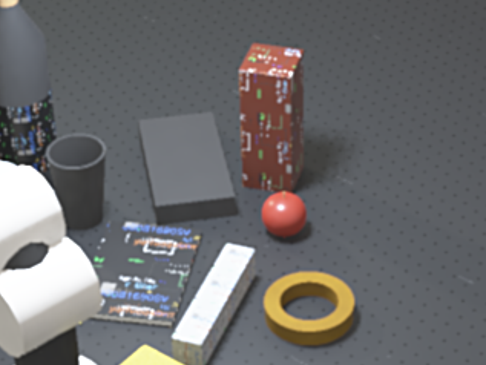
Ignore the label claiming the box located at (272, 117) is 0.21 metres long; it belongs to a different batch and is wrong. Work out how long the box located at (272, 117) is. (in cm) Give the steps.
Depth ≈ 225.2 cm
Endpoints: (271, 46), (271, 190)
Size in pixels = 190 - 46 = 144 px
Focal length ≈ 1620 px
True size = depth * size in pixels / focal length = 225.2 * 144 / 1620 = 20.0 cm
